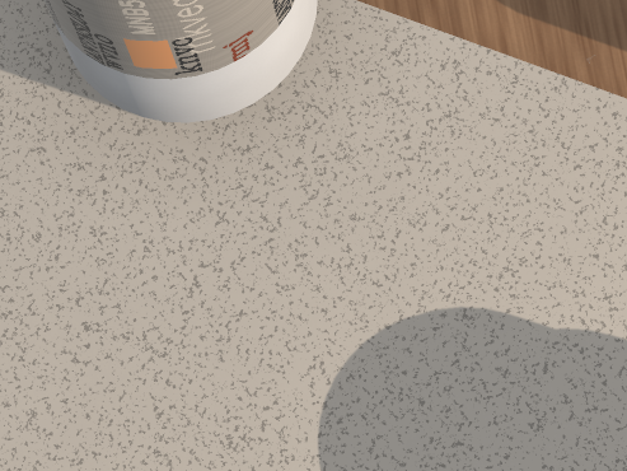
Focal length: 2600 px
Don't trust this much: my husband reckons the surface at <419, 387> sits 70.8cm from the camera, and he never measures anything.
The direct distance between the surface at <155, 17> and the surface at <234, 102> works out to 8.4cm.
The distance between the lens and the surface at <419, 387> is 83.1cm.
